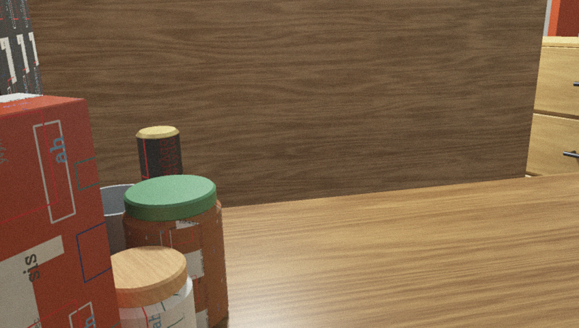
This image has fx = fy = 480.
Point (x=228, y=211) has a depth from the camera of 69.4 centimetres.
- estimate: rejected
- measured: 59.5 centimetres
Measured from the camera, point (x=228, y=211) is 59.5 centimetres away.
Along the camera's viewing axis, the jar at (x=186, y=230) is 33.4 centimetres out.
